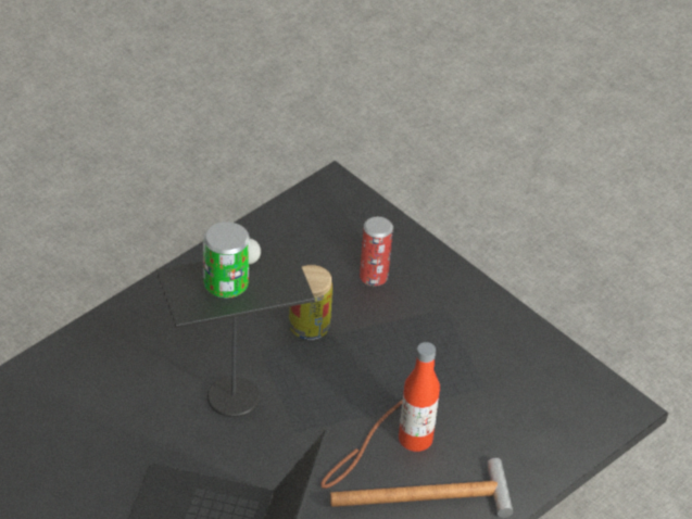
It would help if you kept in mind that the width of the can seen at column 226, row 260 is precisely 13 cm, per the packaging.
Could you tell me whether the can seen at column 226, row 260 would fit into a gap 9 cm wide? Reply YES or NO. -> NO
